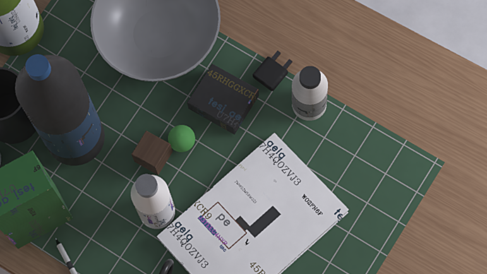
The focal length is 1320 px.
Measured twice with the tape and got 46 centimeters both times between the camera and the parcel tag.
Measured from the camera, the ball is 191 centimeters away.
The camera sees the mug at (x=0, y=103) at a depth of 199 centimeters.
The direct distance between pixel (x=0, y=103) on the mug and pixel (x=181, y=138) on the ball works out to 29 centimeters.
